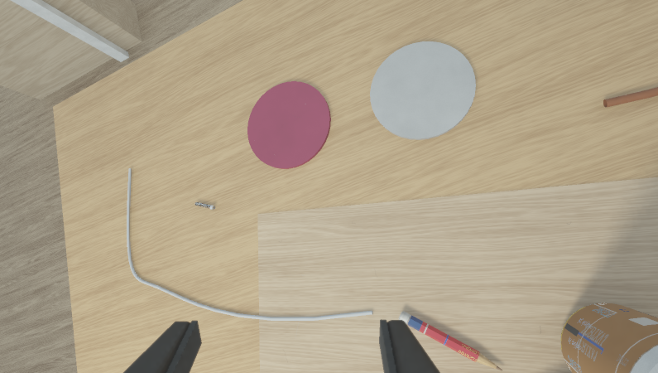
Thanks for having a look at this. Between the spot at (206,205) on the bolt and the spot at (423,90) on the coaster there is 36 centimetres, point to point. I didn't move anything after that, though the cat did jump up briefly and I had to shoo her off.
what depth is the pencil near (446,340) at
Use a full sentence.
The z-distance from the camera to the pencil near (446,340) is 42.3 centimetres.

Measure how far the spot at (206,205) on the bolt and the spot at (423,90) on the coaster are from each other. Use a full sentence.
A string stretched from the spot at (206,205) on the bolt to the spot at (423,90) on the coaster would measure 36 centimetres.

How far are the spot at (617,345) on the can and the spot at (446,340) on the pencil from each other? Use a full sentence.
Measured point to point, the spot at (617,345) on the can and the spot at (446,340) on the pencil are 17.5 centimetres apart.

